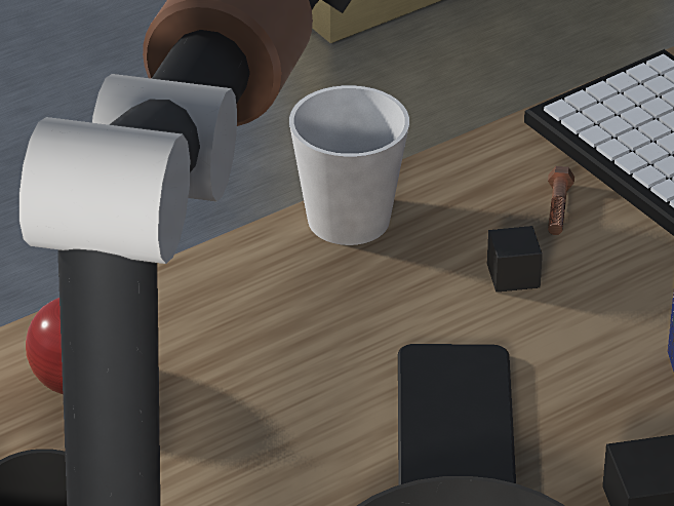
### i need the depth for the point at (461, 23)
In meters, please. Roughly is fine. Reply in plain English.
Depth: 3.44 metres.

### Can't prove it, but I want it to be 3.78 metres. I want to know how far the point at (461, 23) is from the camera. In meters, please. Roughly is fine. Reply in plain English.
Estimated at 3.44 metres.

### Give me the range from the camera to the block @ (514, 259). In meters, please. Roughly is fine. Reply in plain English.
Roughly 1.8 metres.

